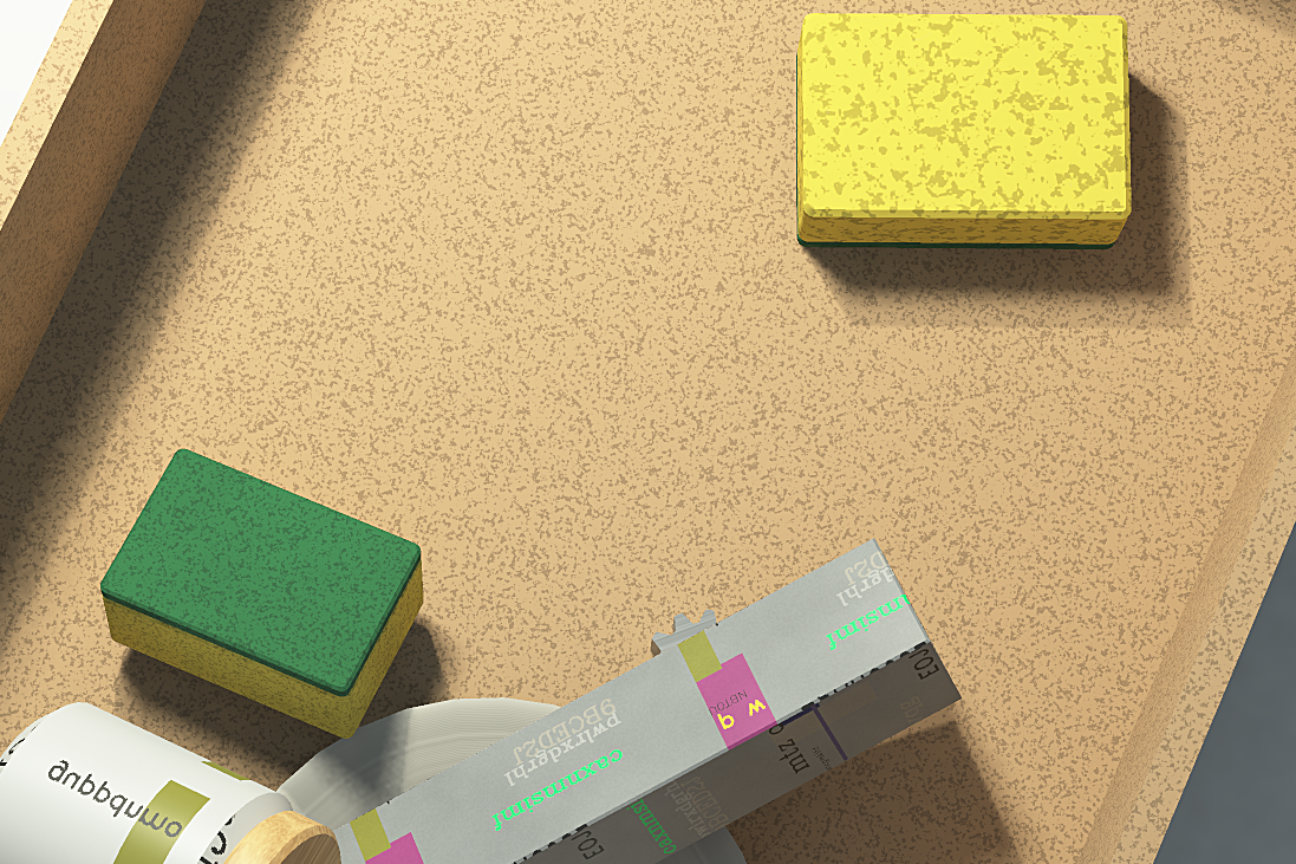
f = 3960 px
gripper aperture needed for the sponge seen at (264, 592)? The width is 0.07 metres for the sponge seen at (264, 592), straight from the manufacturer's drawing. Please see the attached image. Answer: 0.07 metres, going by the figure you gave.
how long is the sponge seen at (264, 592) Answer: 0.1 metres.
